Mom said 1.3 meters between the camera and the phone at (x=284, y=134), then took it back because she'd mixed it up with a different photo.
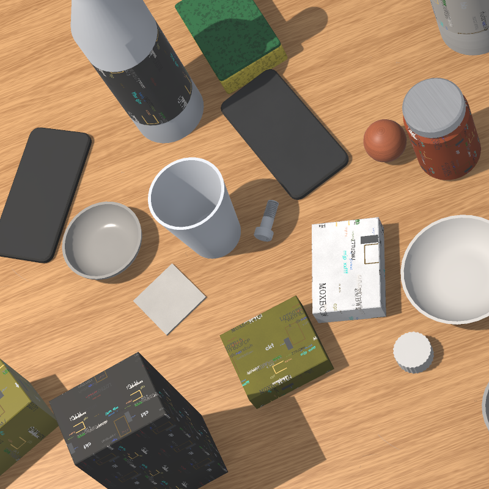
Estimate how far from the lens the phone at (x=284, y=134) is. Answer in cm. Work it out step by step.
True span ≈ 7.2 cm
Edges: (257, 156), (311, 112)
Span in the image = √((311 − 257)² + (156 − 112)²) = 70 px
Focal length ≈ 1490 px
Distance from the camera = focal length × true span ÷ span in the image = 1490 × 7.2 ÷ 70 = 153.3 cm
